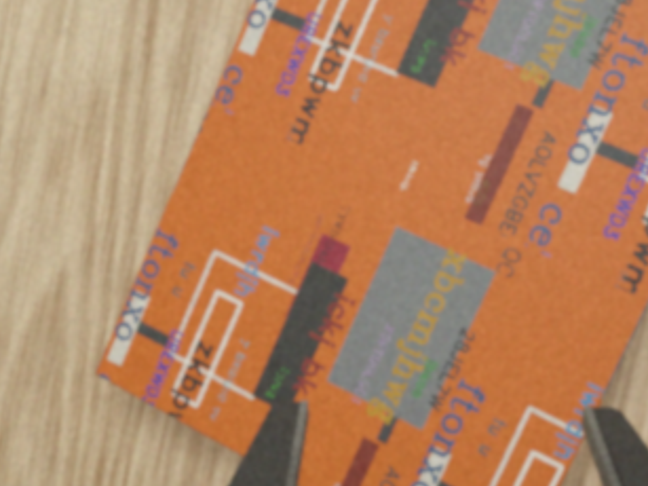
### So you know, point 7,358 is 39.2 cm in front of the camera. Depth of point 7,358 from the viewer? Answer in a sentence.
Along the camera's viewing axis, point 7,358 is 39.2 cm out.

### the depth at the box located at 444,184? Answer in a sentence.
Relative to the camera, the box located at 444,184 sits at a depth of 30.6 cm.

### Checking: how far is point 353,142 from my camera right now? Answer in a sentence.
Point 353,142 sits 31.7 cm from the camera.

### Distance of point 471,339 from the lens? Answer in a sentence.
The distance between the lens and point 471,339 is 29.9 cm.

